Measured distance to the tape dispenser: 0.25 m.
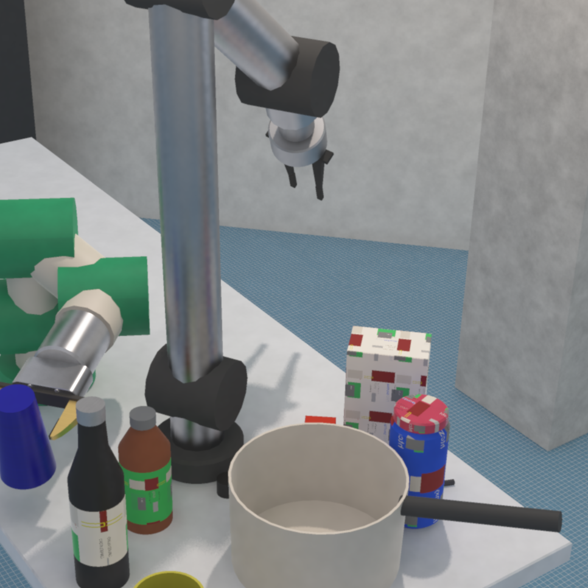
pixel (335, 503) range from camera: 1.47 m
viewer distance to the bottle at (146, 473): 1.37 m
